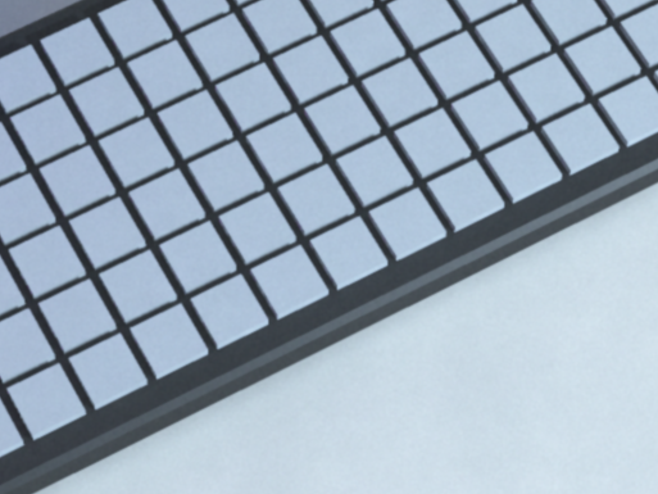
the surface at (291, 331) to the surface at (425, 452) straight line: 5 cm.
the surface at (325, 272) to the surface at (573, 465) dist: 8.8 cm.
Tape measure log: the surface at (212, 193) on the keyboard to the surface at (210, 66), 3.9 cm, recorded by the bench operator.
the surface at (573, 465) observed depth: 70.6 cm.
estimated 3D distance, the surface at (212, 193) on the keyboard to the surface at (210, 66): 3.9 cm.
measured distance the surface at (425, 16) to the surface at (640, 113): 6.5 cm.
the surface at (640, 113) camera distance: 73.4 cm.
